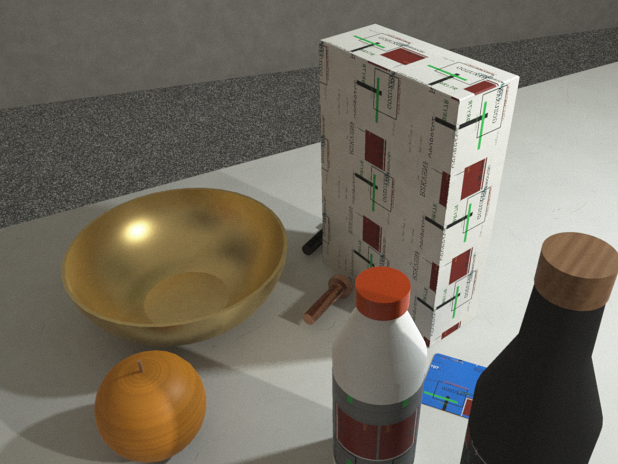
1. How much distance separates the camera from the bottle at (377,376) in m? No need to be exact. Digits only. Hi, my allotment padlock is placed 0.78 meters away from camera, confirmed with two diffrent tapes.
0.35
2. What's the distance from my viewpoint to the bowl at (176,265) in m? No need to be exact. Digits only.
0.61
